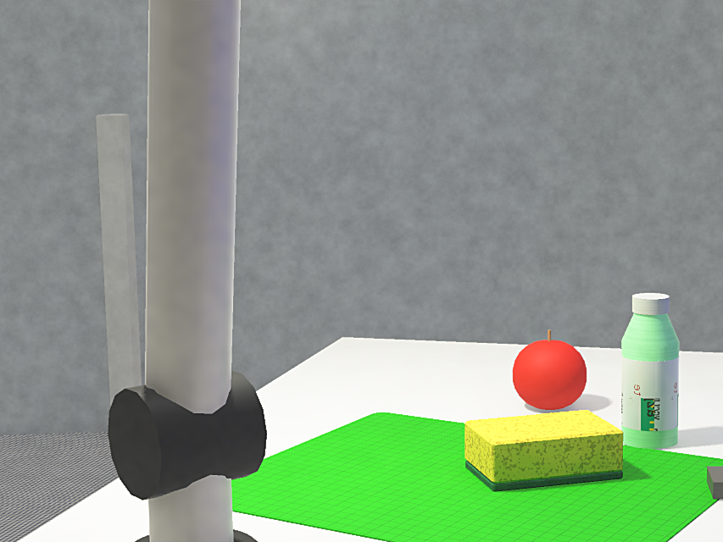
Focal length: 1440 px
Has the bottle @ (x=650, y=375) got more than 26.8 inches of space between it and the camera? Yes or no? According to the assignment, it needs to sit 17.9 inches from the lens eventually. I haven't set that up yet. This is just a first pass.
yes

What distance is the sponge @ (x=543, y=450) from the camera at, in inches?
43 inches

